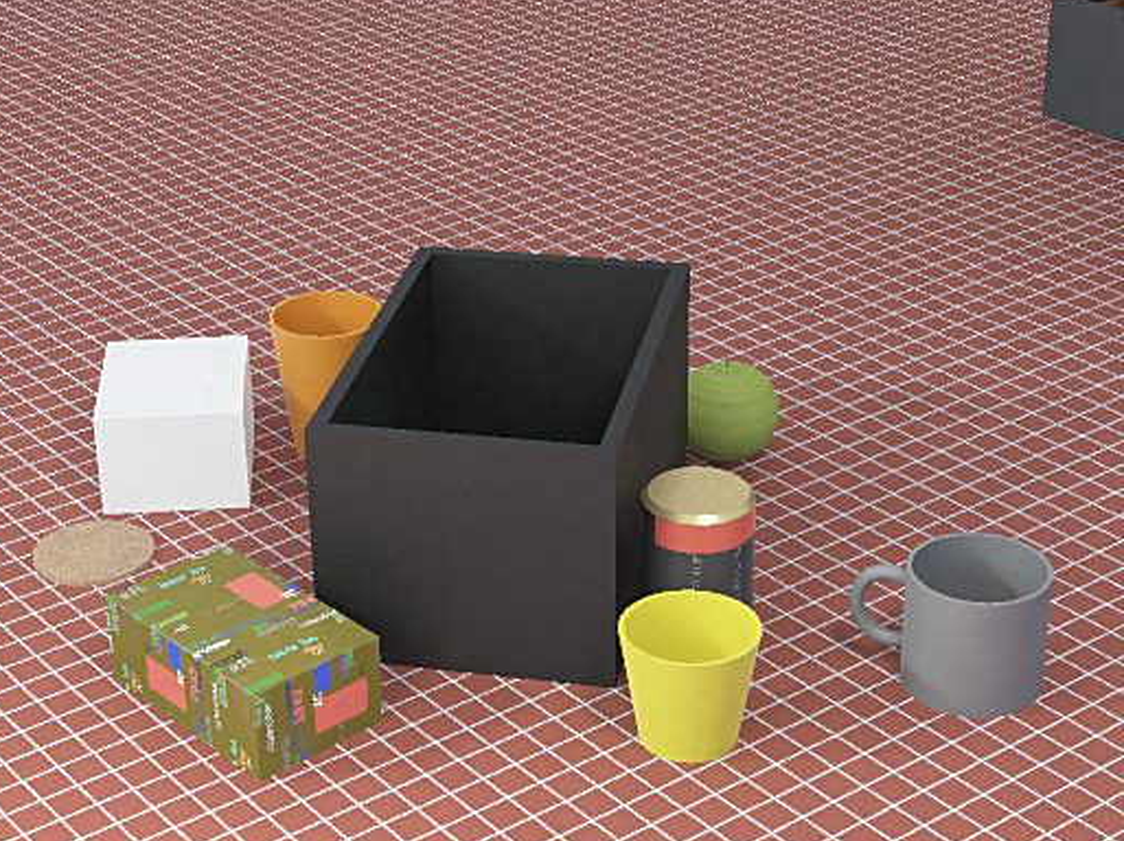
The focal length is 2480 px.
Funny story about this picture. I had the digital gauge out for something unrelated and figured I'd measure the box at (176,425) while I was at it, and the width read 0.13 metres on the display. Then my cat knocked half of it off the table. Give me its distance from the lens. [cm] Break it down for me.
Physical size ≈ 13.0 cm (as stated)
Edges: (94, 428), (252, 421)
Size in the image = √((252 - 94)² + (428 - 421)²) = 158 px
Distance from the camera = focal length · physical size / size in the image = 2480 · 13.0 / 158 = 204.1 cm
